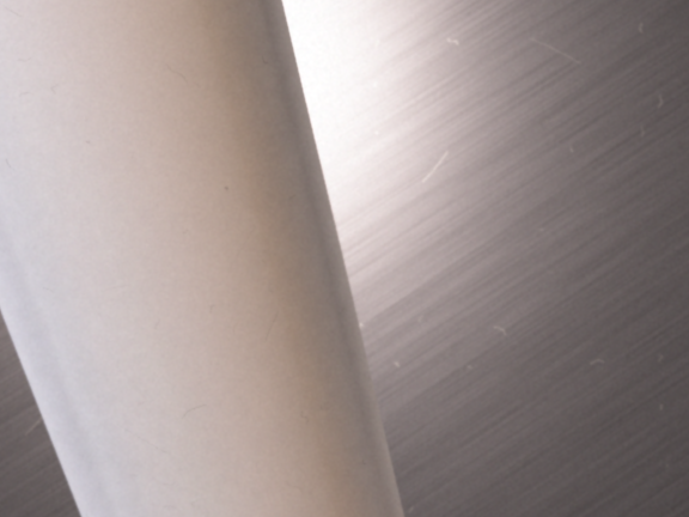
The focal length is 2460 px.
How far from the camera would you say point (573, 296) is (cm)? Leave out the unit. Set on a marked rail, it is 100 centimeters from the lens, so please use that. 100
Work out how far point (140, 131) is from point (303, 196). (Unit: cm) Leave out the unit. 6
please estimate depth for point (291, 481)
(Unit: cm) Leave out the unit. 55
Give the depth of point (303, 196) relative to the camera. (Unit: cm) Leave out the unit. 51
